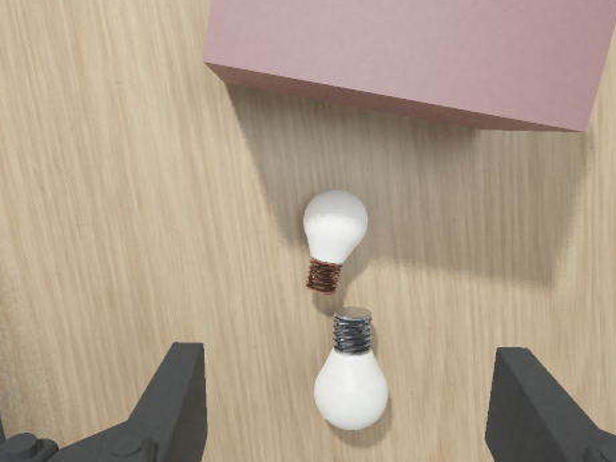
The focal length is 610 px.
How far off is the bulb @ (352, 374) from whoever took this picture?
252 mm
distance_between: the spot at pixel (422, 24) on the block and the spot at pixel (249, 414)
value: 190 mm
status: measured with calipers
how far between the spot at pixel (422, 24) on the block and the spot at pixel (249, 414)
190 mm
